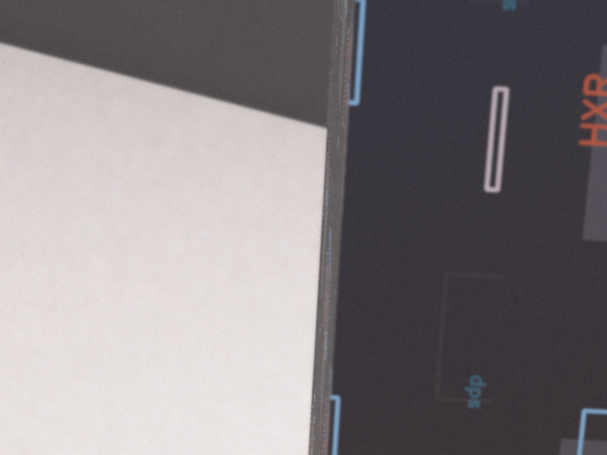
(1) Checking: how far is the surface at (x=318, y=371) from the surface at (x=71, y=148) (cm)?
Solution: 304.4 centimeters
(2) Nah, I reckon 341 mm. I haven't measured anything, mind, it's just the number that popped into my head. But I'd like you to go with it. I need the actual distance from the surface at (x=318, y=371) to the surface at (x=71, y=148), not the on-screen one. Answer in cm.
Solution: 304.4 centimeters
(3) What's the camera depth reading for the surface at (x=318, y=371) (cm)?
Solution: 47.4 centimeters
